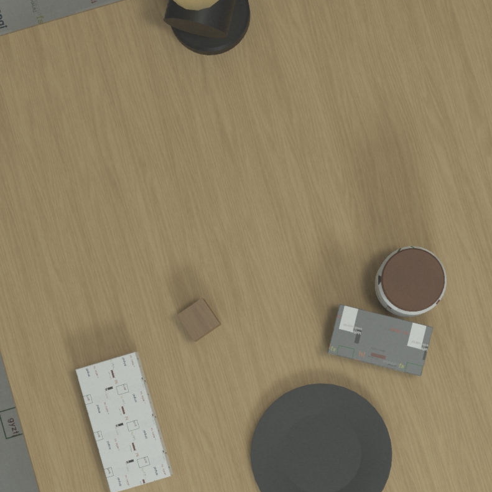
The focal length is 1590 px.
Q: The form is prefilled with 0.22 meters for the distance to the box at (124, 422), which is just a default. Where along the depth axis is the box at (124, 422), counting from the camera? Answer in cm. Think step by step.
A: True size ≈ 8.6 cm
Edges: (93, 431), (155, 413)
Size in pixels = sqrt((155 - 93)^2 + (431 - 413)^2) = 65 px
Distance from the camera = focal length * true size / size in pixels = 1590 * 8.6 / 65 = 210.4 cm
